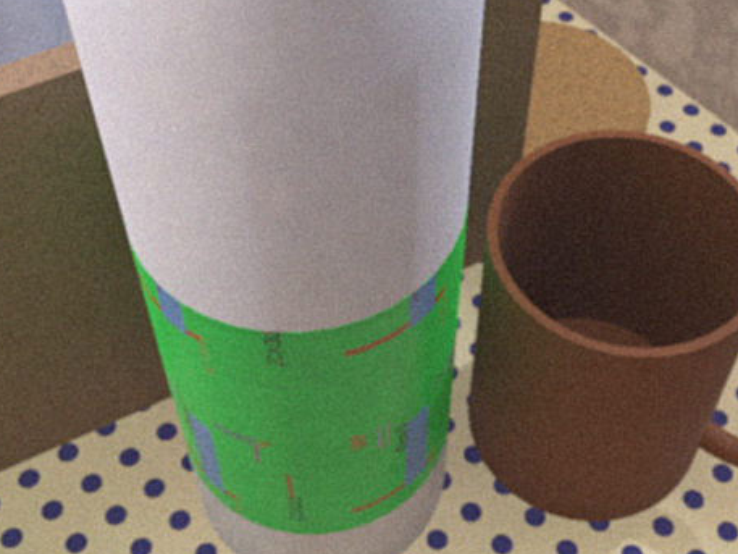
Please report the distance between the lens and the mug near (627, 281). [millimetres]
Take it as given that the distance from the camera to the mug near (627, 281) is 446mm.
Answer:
446mm
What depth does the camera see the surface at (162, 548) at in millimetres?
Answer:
424mm
